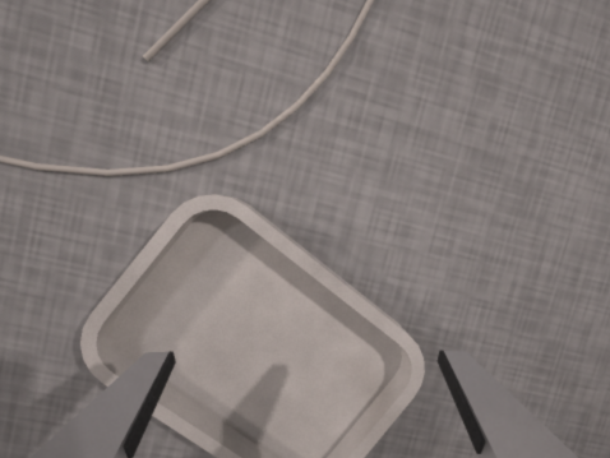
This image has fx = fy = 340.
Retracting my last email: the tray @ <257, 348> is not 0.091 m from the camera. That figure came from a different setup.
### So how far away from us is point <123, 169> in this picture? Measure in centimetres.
~17.5 cm

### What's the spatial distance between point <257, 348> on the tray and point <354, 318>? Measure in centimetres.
~5.5 cm

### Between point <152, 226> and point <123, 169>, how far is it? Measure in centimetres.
~3.1 cm

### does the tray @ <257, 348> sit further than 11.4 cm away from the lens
yes

